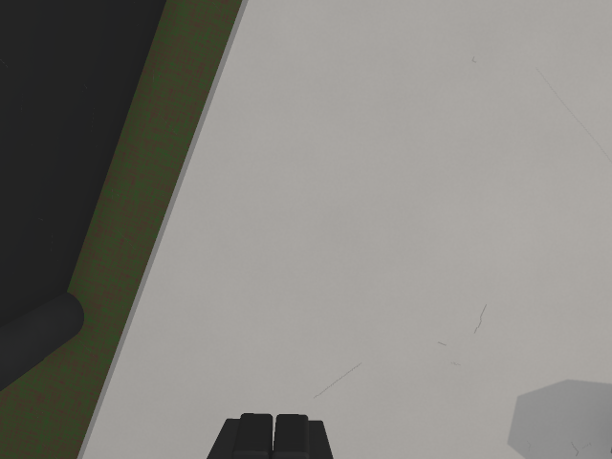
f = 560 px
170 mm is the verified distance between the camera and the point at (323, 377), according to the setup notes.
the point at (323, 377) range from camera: 170 mm.
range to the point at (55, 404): 986 mm.
